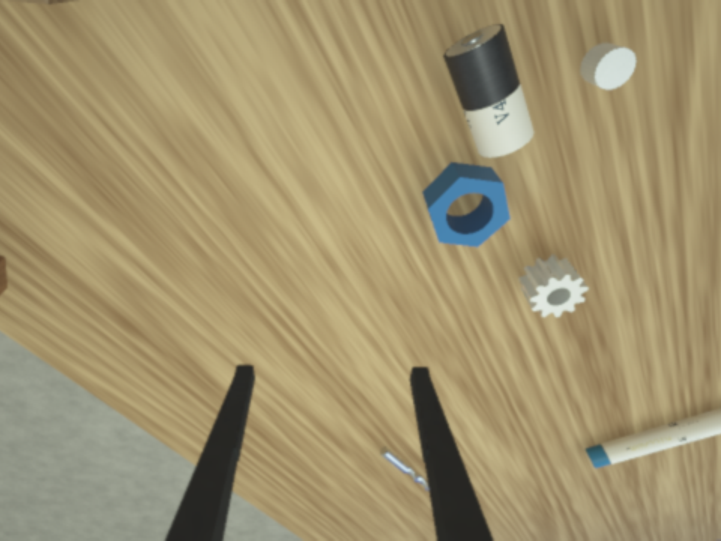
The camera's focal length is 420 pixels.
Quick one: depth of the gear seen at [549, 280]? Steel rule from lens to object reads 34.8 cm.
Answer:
It's 34.8 cm away.
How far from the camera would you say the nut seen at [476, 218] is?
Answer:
The depth is 32.8 cm.
